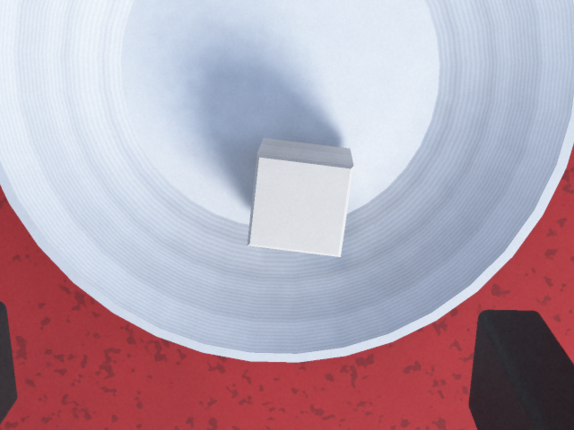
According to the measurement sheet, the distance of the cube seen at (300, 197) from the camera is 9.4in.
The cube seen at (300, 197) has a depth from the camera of 9.4in.
